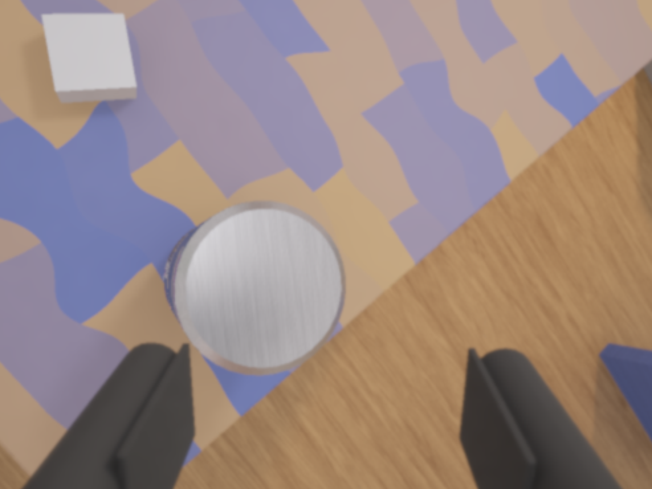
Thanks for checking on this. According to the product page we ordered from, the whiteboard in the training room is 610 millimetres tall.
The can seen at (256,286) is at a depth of 209 millimetres.
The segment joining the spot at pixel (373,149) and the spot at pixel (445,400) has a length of 990 millimetres.
